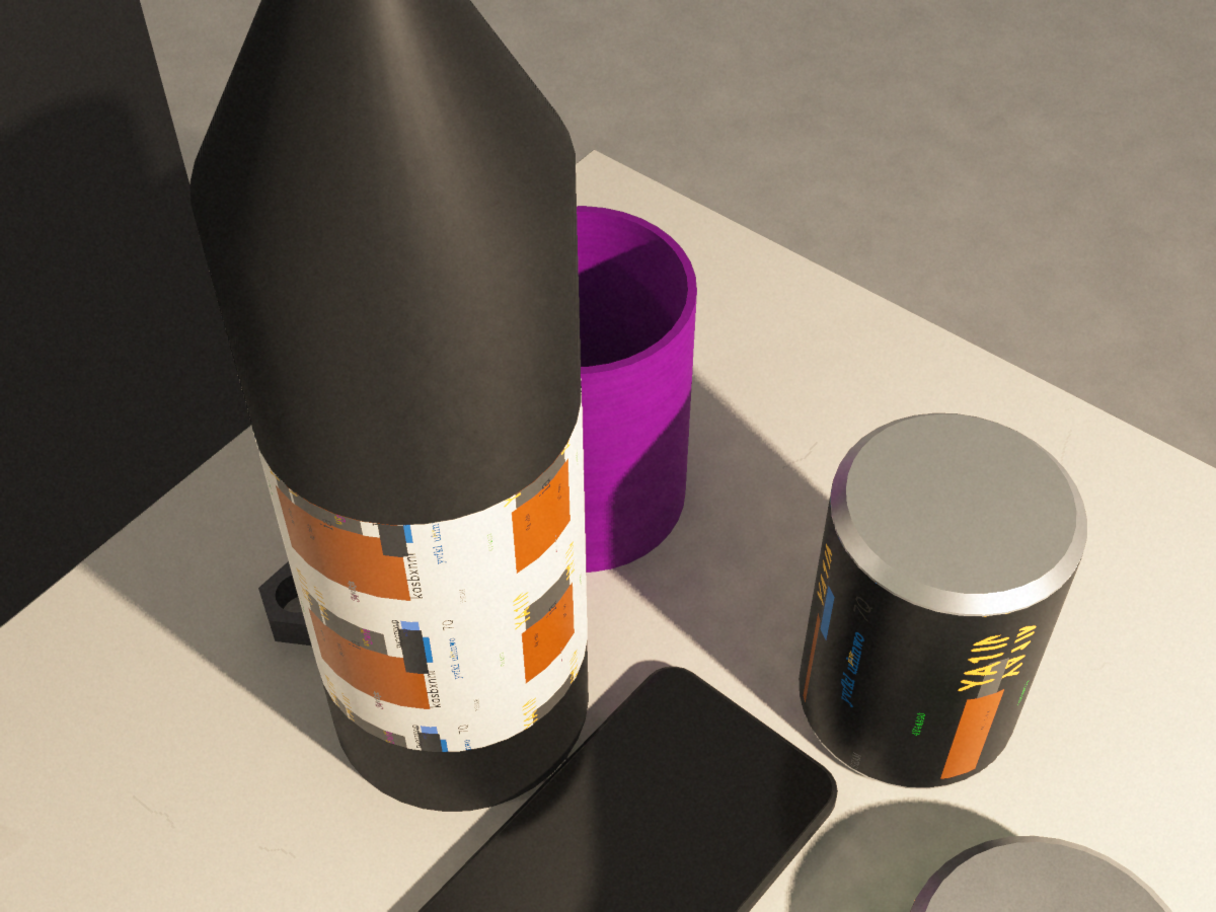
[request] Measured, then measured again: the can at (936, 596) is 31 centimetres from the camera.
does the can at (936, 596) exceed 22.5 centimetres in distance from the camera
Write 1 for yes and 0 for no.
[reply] 1
